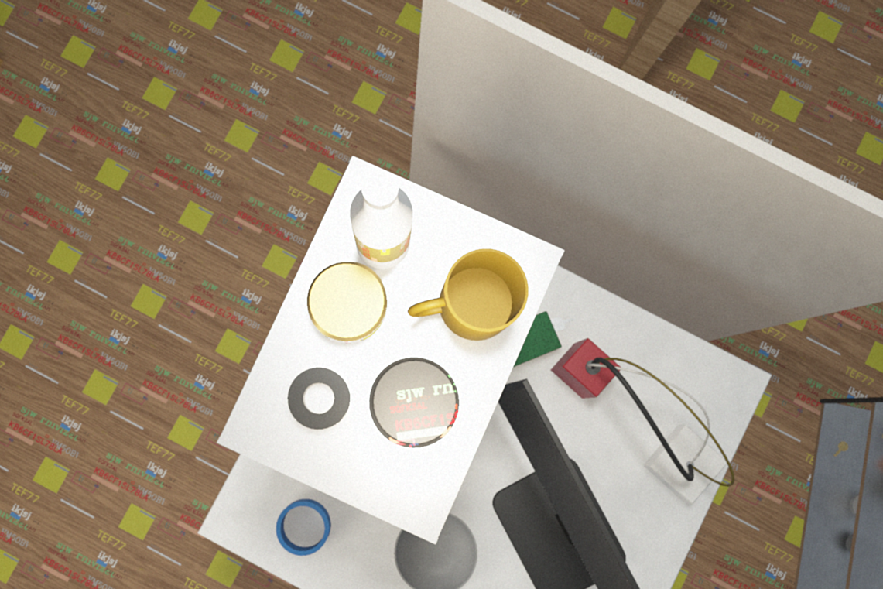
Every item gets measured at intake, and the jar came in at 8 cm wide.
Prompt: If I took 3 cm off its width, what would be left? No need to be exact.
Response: Going by the figure you gave, it's 5 cm.

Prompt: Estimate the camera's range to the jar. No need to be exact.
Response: The depth is 78 cm.

